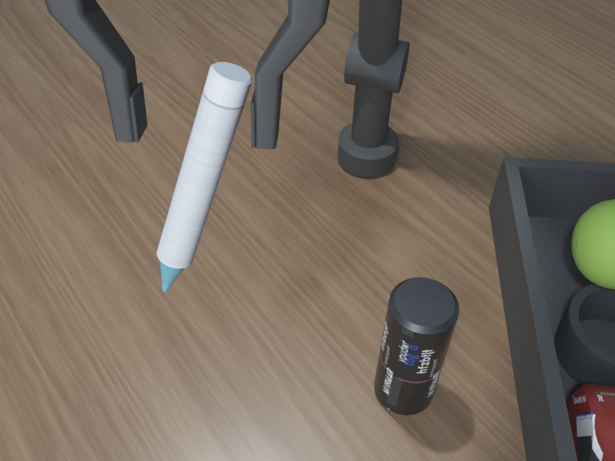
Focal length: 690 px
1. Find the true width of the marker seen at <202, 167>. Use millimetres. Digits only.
16
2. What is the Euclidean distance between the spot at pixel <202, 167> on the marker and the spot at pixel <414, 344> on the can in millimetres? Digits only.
298
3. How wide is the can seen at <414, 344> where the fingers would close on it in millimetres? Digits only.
51
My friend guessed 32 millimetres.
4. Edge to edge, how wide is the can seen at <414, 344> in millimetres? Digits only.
51
